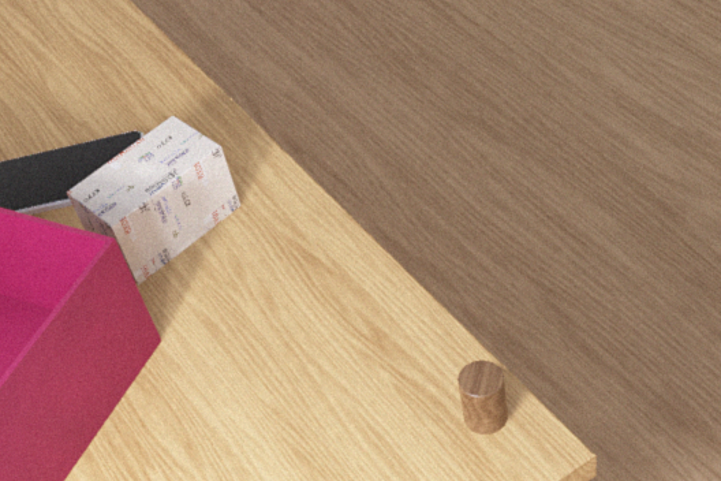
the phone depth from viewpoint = 109.7 centimetres
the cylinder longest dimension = 5.3 centimetres
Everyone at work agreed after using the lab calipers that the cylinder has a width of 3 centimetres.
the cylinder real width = 3 centimetres
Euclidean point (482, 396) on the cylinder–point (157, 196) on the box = 33.1 centimetres
